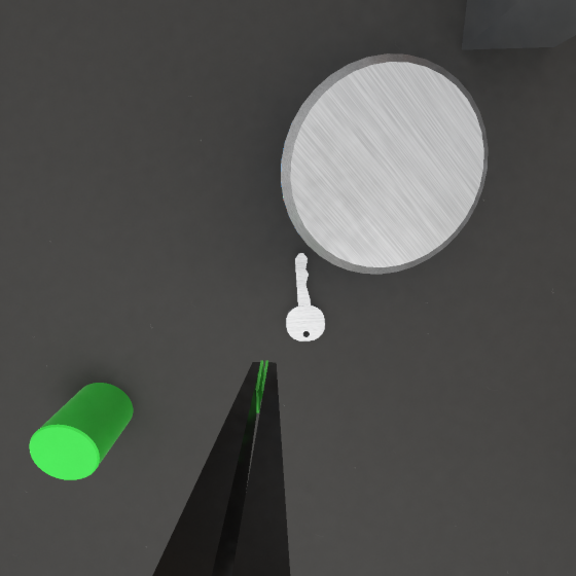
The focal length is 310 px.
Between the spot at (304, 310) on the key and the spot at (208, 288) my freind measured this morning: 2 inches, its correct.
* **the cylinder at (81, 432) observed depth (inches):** 6
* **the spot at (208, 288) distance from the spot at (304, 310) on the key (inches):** 2
